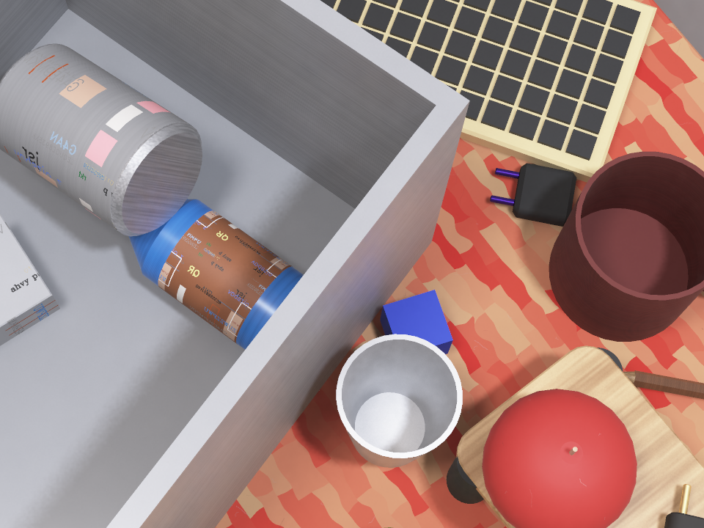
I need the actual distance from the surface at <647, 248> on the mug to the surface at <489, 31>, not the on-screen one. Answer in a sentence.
It's about 17 centimetres.
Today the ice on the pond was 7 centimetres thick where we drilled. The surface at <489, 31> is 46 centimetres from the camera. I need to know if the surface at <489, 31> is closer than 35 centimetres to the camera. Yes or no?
no
